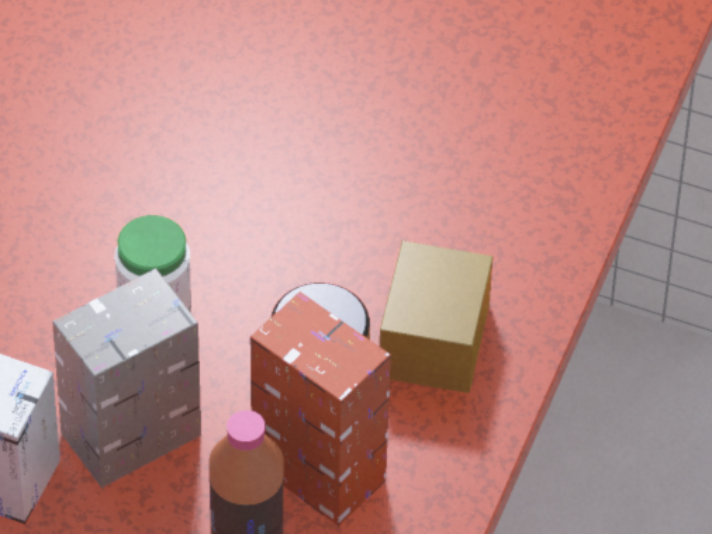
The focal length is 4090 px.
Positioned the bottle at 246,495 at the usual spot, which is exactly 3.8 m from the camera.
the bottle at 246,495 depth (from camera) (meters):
3.8
